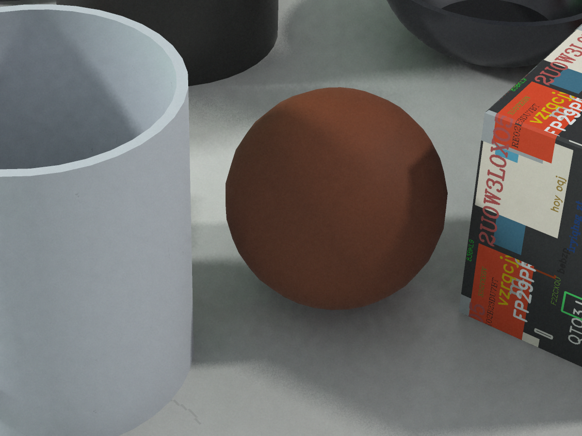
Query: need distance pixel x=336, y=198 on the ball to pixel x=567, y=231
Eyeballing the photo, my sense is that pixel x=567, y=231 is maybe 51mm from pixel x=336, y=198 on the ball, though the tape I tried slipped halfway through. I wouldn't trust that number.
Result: approx. 65mm
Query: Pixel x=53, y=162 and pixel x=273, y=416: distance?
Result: approx. 102mm
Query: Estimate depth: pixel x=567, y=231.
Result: approx. 397mm
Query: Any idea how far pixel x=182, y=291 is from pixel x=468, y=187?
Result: approx. 139mm
